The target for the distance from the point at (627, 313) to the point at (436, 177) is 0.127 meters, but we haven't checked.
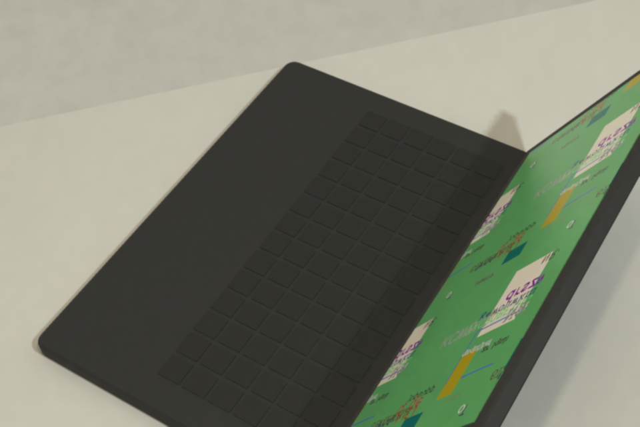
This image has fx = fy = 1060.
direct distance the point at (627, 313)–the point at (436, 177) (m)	0.161
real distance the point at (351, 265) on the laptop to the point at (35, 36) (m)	1.519
